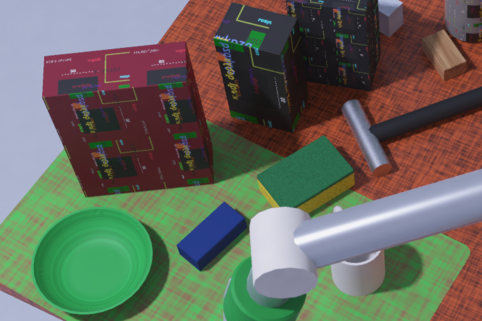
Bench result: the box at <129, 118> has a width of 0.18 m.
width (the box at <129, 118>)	0.18 m
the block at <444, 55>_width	0.04 m
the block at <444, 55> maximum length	0.07 m
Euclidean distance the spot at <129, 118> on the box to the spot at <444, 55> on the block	0.45 m
